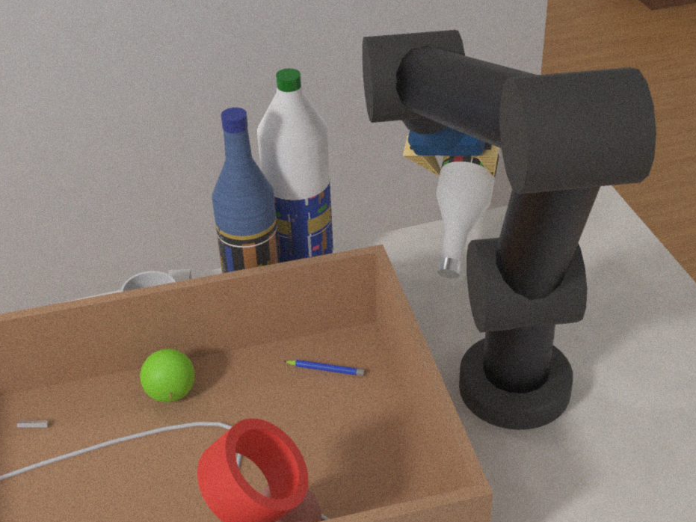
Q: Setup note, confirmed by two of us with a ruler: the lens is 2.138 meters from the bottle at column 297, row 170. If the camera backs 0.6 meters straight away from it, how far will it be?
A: 2.738 meters
